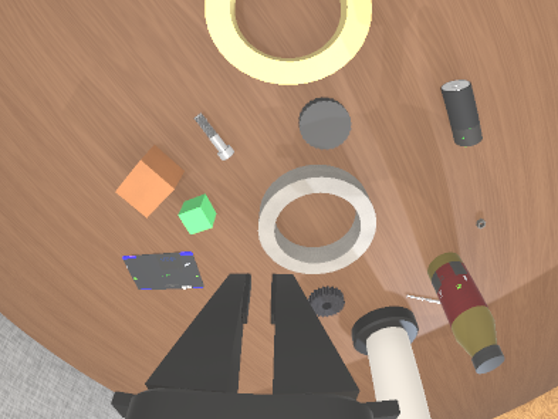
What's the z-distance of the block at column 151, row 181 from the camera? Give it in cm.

The block at column 151, row 181 has a depth from the camera of 23.9 cm.

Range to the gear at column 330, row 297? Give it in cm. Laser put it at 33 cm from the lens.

The range from the camera to the gear at column 330, row 297 is 33 cm.

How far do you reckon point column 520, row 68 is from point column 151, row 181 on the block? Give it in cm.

The vector from point column 151, row 181 on the block to point column 520, row 68 has a length of 32.2 cm.

